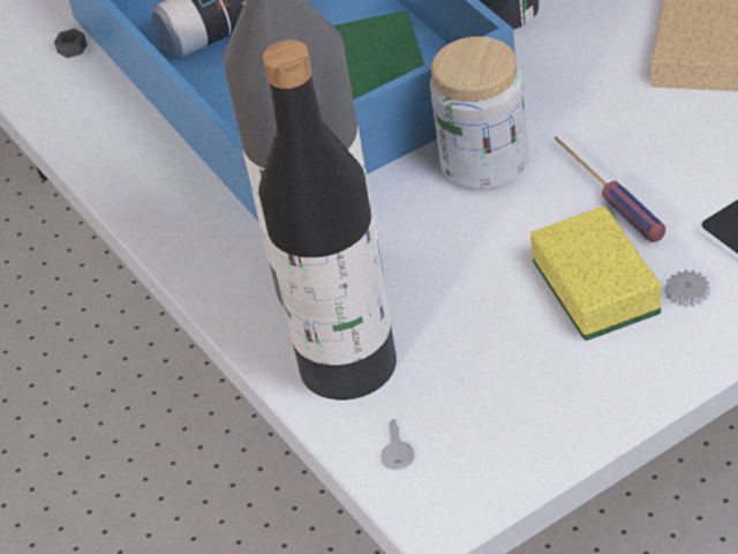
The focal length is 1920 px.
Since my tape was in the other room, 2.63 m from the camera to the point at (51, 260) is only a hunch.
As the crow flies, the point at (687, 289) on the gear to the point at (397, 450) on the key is 0.26 m.
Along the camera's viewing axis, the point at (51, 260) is 2.57 m out.
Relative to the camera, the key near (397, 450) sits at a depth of 1.4 m.
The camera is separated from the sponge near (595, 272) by 1.46 m.
